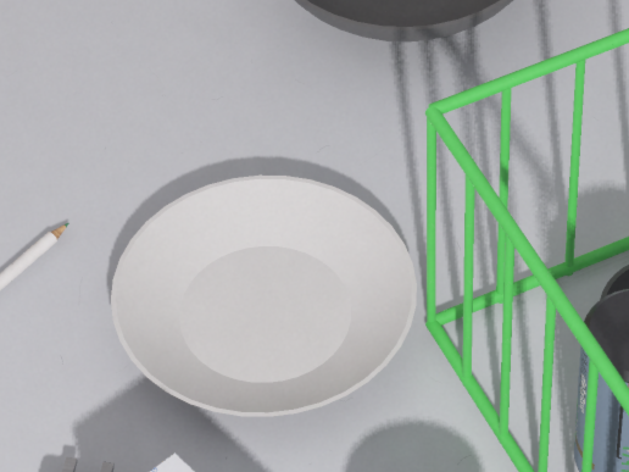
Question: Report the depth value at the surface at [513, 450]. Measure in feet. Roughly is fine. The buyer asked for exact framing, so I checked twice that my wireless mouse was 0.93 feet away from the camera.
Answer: 6 feet.

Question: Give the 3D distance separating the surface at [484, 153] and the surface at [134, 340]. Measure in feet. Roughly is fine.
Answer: 1 foot

